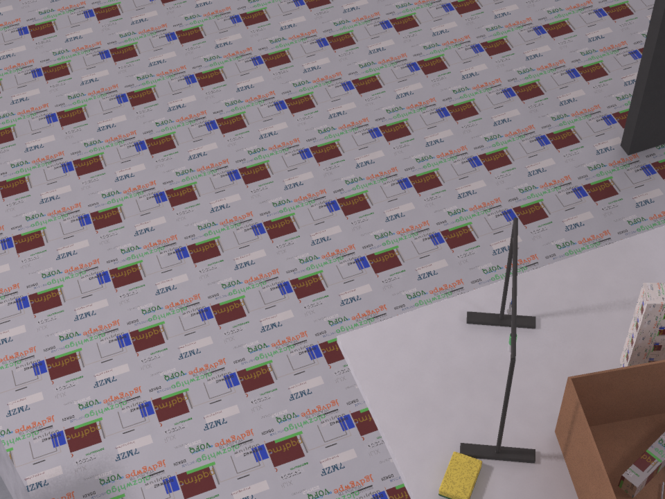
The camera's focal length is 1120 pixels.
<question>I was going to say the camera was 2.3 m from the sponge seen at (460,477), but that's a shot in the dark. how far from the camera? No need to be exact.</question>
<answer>2.4 m</answer>
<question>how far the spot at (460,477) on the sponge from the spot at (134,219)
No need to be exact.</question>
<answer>2 m</answer>
